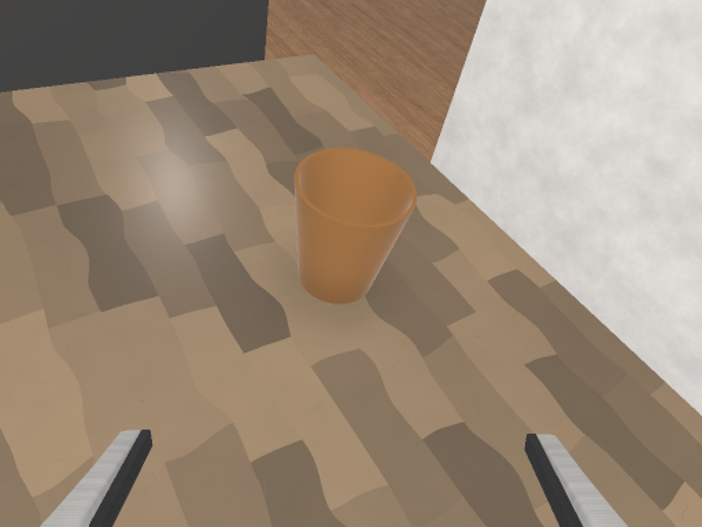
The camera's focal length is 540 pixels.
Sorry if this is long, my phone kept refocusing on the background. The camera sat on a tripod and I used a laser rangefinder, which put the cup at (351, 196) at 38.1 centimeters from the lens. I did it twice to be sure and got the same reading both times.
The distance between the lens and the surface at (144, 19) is 62.9 centimeters.
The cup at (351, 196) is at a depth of 38.1 centimeters.
